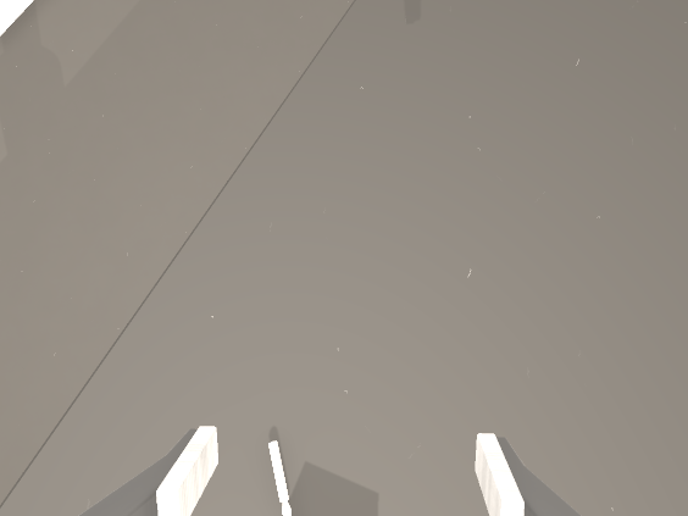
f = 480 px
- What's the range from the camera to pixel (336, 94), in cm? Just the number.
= 37.5
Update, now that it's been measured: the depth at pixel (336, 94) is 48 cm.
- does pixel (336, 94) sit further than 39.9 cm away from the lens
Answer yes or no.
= yes
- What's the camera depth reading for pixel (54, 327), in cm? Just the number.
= 143.5
